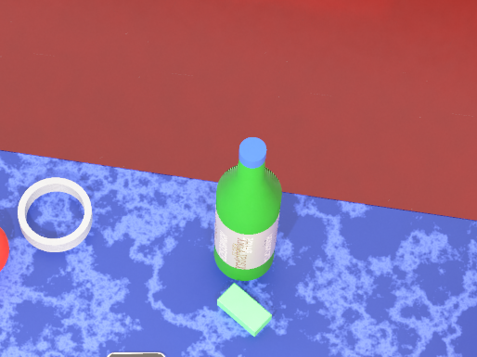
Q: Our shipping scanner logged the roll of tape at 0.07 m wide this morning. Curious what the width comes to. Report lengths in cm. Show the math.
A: Real size = 7.0 cm (given)
No estimate is needed, so the answer is 7.0 cm.
